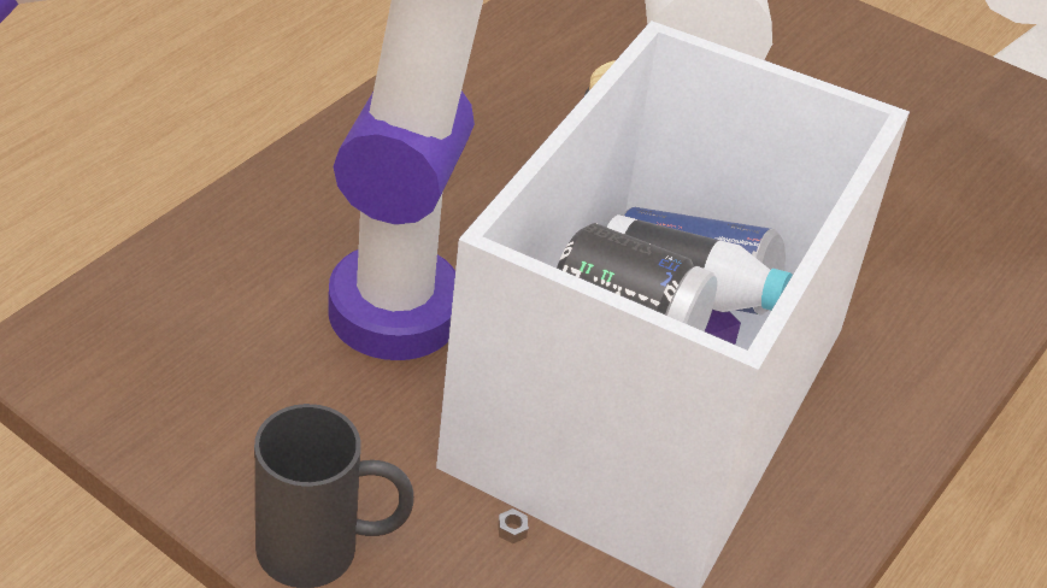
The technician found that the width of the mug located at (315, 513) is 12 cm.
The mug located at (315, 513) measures 12 cm across.
